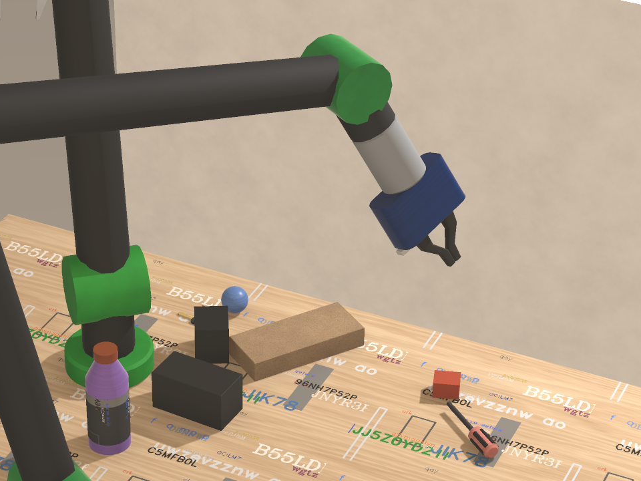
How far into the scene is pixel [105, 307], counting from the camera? 2.69 metres
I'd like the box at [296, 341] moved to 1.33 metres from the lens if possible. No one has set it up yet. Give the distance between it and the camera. 2.81 metres
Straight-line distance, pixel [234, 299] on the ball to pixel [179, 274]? 0.14 metres
